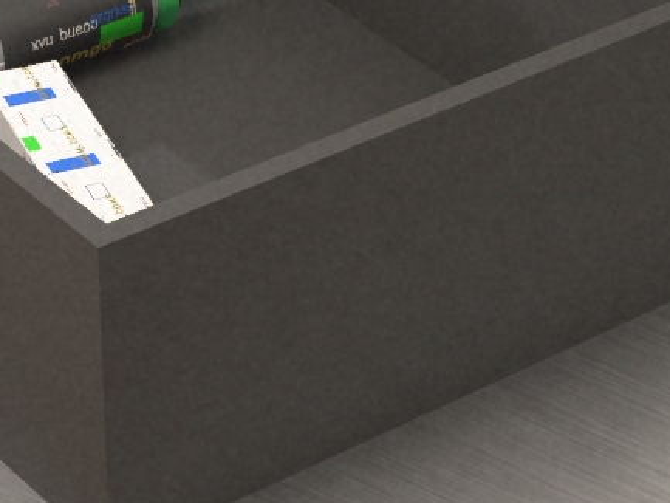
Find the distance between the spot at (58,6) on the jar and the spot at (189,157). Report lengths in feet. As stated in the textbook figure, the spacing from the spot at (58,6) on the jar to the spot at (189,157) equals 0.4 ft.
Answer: 0.4 ft
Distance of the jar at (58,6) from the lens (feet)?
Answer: about 6.2 ft
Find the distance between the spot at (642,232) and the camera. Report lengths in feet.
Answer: about 5.6 ft
